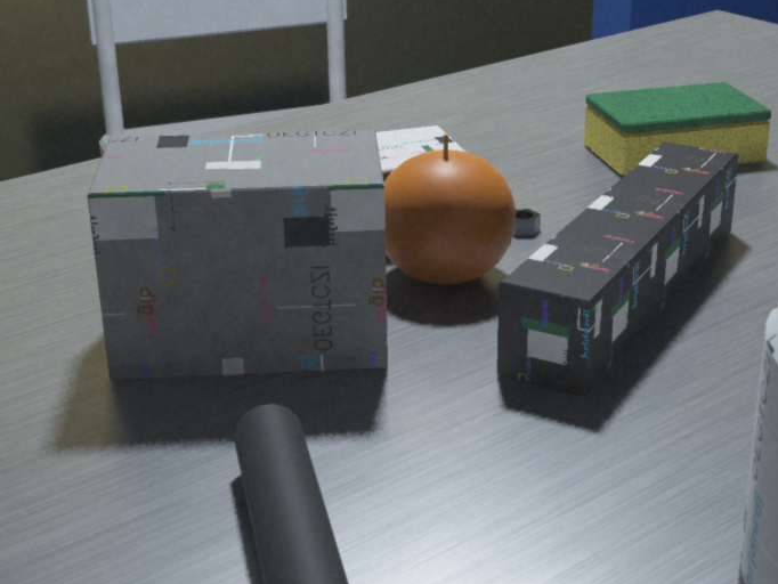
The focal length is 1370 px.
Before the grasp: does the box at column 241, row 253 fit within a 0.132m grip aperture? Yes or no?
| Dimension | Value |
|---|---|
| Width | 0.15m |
No
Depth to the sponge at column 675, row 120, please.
1.016m
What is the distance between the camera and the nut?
0.919m
